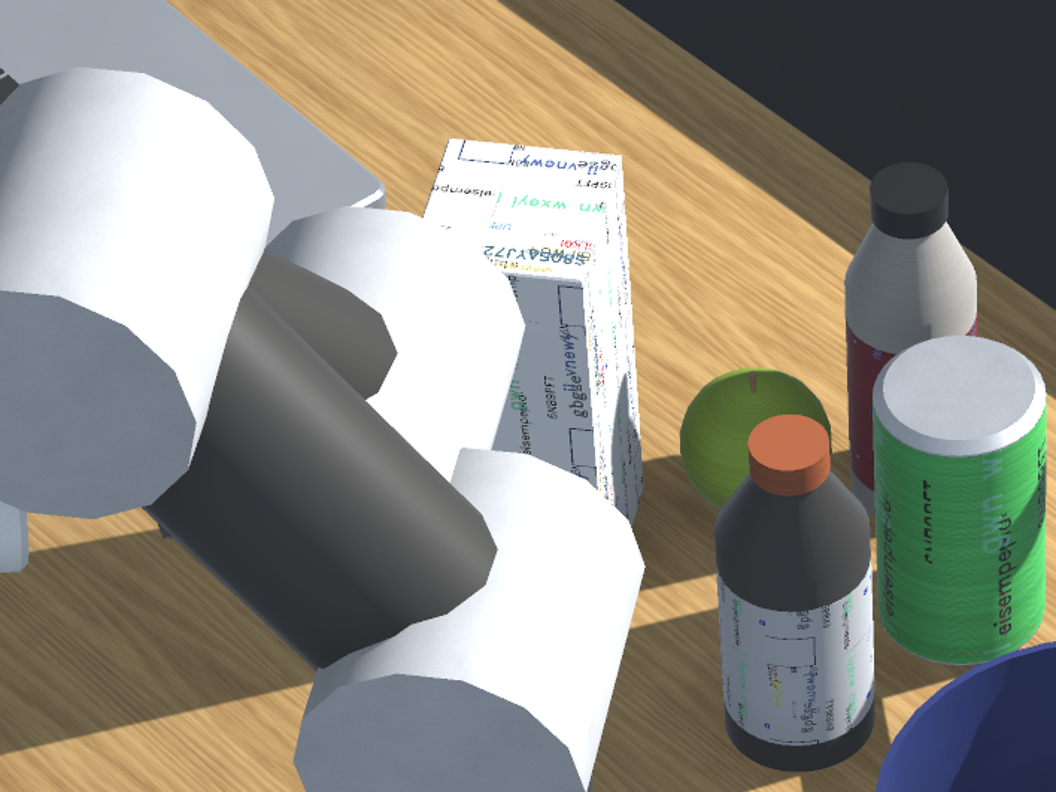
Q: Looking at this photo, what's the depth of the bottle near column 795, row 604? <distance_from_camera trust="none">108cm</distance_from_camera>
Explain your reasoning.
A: Actual size ≈ 5.8 cm
Edge pixels: (718, 595), (871, 591)
Size in the image = √((871 − 718)² + (595 − 591)²) = 153 px
Focal length ≈ 5580 px
Distance = focal length × actual size ÷ size in the image = 5580 × 5.8 ÷ 153 = 211.5 cm
